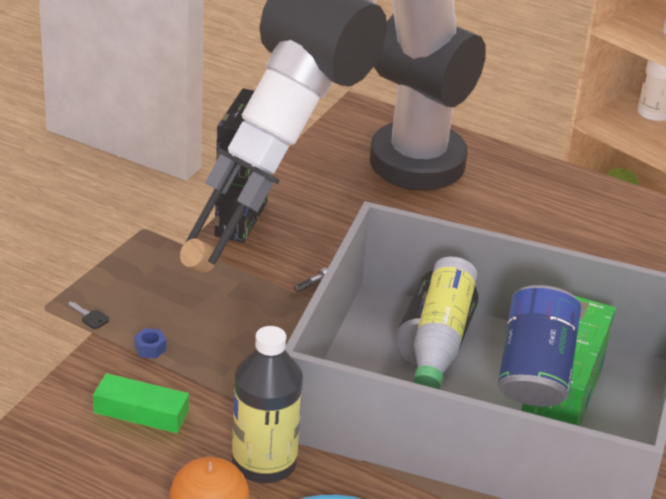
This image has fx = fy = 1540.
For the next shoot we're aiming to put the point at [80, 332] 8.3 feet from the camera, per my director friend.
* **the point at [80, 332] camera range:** 10.3 feet.
